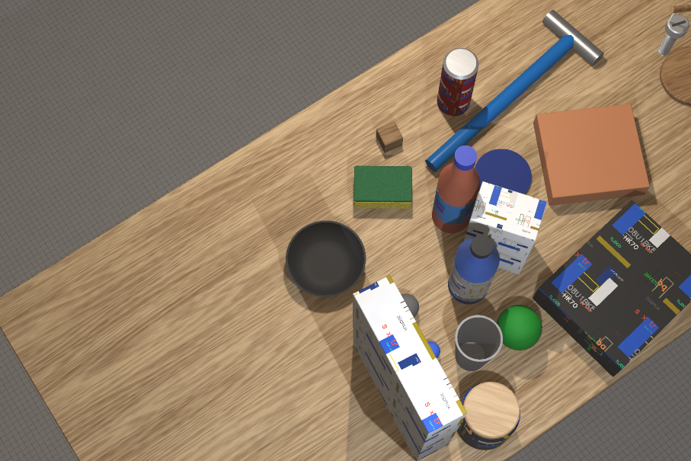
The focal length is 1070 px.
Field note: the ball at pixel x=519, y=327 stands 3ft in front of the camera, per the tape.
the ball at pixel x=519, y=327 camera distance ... 3ft
